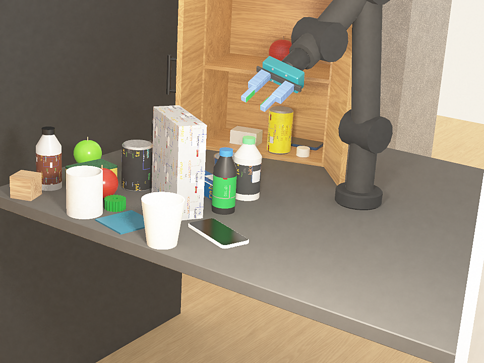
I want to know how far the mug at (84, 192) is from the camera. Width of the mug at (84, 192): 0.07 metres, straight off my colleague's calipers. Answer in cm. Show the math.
Physical size ~ 7.0 cm (from the question)
Endpoints: (66, 192), (102, 192)
Size in the image = 102 - 66 = 36 px
Focal length ~ 850 px
Distance = focal length * physical size / size in the image = 850 * 7.0 / 36 = 165.3 cm
